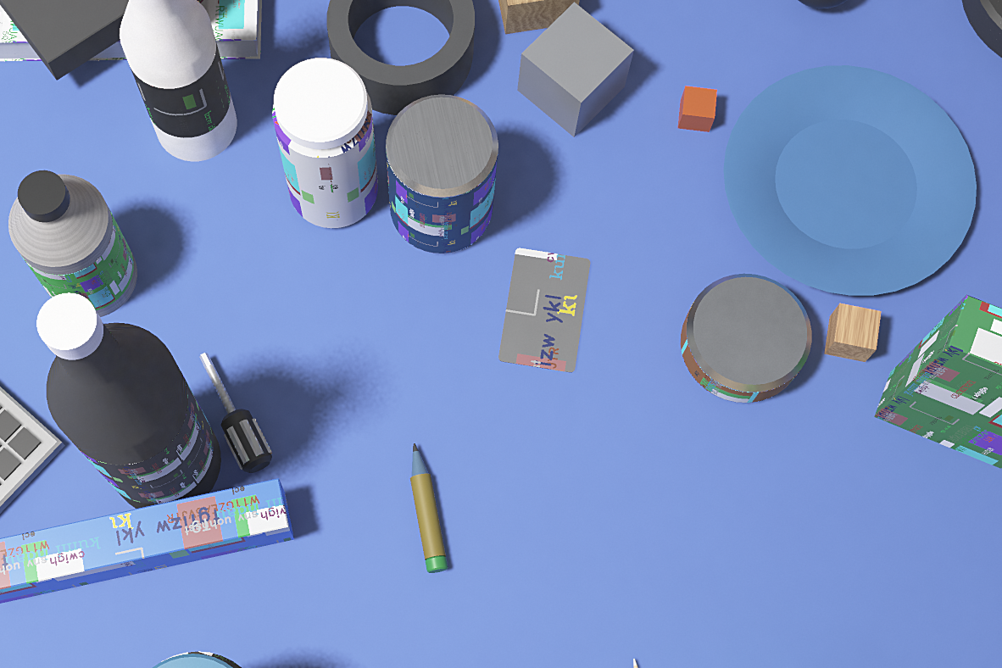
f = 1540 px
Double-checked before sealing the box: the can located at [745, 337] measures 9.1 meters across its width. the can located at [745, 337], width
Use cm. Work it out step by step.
9.1 meters can't be right, so I'll go by the picture.
Depth ≈ 103.9 cm
Edge pixels: (692, 303), (797, 372)
Size in pixels = √((797 - 692)² + (372 - 303)²) = 126 px
Real size = depth · size in pixels / focal length = 103.9 · 126 / 1540 = 8.5 cm
